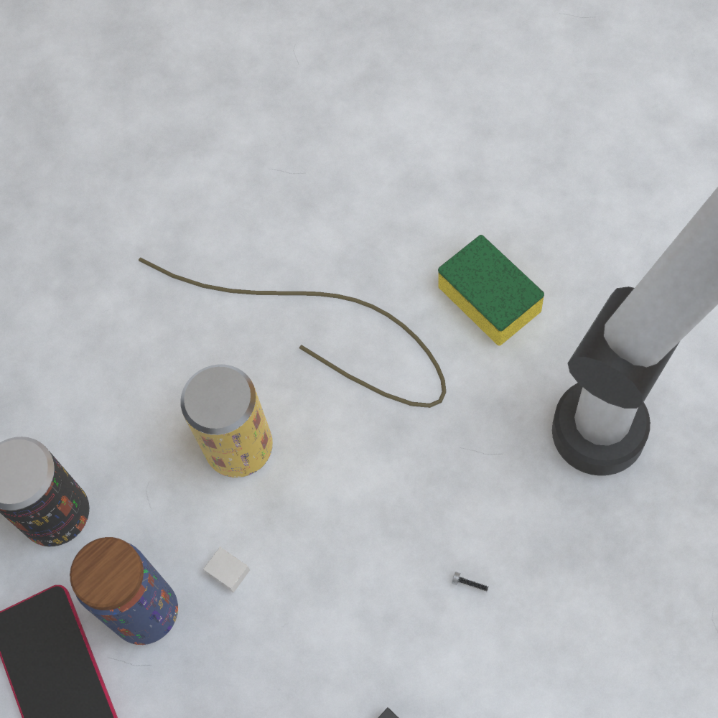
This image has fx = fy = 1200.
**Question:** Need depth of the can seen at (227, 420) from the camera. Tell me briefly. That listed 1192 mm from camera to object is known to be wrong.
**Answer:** Looks like 1026 mm.

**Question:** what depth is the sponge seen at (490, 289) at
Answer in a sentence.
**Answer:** That's 1155 mm.

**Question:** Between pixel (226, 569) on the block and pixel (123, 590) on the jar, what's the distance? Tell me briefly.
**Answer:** Looks like 151 mm.

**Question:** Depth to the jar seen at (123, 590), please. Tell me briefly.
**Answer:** Somewhere near 945 mm.

